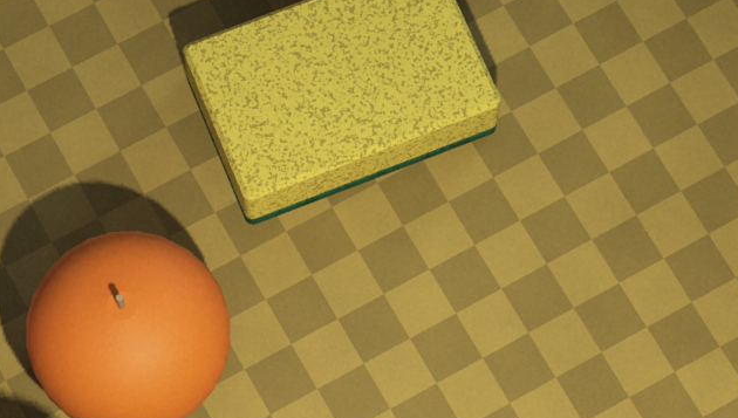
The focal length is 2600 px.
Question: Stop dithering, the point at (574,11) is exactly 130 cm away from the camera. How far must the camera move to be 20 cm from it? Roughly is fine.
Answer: 110 cm

